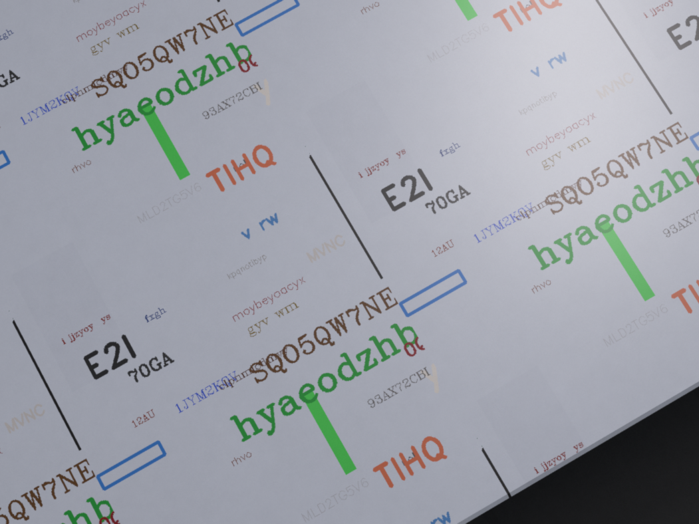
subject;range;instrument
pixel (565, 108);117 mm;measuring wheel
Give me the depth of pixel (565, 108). 117 mm
